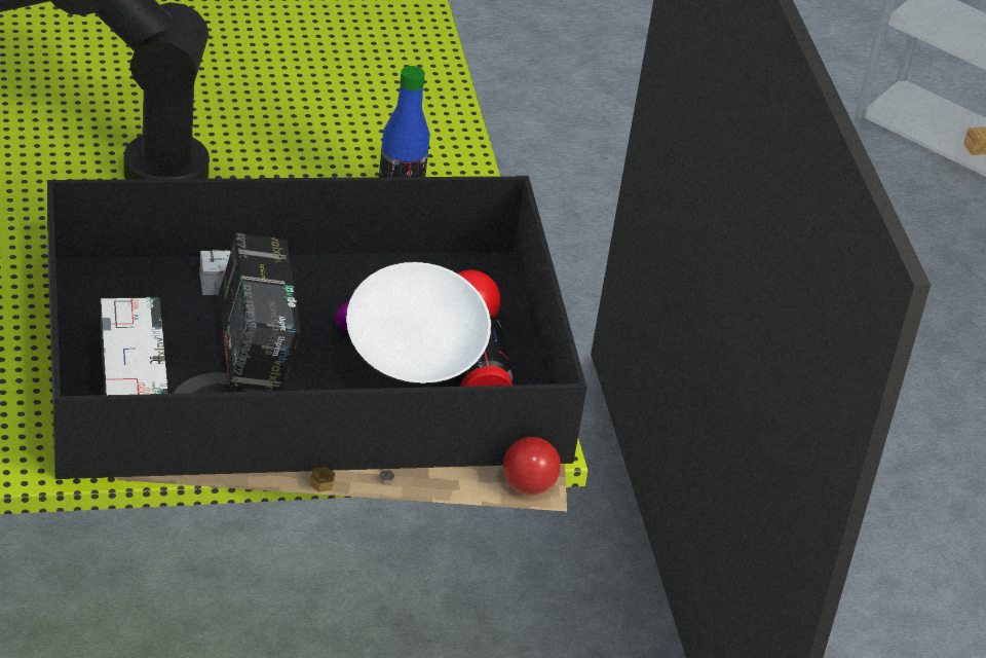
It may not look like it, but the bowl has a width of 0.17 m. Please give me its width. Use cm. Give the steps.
Physical size = 17.0 cm (from the question)
No estimate is needed, so the answer is 17.0 cm.
